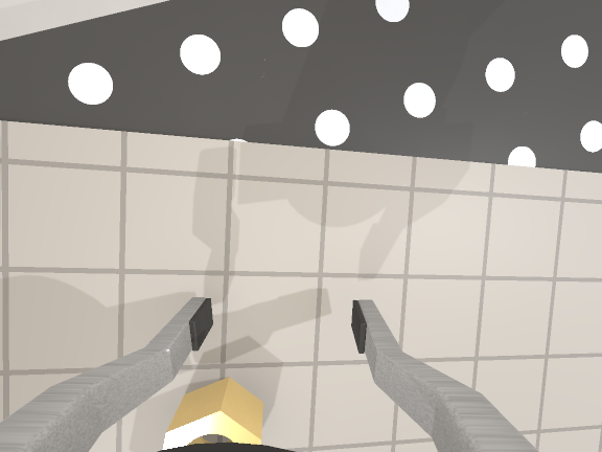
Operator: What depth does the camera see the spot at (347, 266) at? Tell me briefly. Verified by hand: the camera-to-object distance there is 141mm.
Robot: Depth: 141mm.
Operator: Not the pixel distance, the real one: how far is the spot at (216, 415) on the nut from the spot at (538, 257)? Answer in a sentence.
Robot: It comes to 210mm.
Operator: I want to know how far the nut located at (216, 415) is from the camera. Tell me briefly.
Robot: 115mm.
